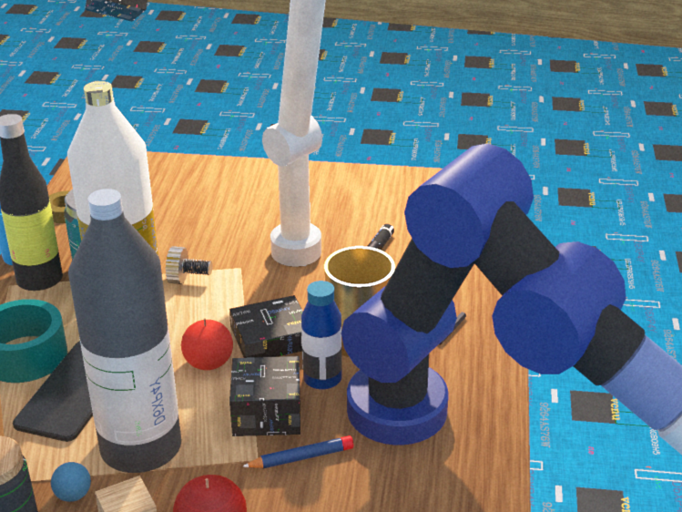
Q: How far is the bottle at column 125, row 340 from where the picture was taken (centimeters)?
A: 107.9 centimetres
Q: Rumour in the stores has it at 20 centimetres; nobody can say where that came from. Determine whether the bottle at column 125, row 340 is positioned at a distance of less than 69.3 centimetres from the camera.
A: no
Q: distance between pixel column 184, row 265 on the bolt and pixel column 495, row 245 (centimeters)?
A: 55.8 centimetres
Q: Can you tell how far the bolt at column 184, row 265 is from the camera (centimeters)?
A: 144.3 centimetres
